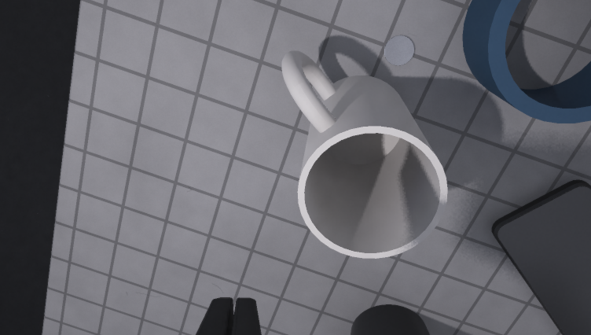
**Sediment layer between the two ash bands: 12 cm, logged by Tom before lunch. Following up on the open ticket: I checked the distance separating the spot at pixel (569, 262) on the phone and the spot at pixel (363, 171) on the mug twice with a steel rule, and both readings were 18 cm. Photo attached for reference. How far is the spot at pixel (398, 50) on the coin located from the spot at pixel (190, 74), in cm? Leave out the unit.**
15.1

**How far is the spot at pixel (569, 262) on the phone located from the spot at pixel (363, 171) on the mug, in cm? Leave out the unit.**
18

